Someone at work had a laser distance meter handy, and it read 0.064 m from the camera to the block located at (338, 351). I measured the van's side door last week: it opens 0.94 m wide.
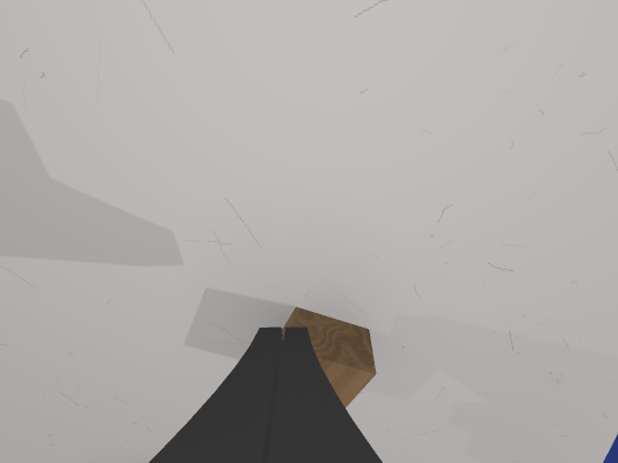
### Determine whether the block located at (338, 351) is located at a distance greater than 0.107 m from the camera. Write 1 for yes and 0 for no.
0

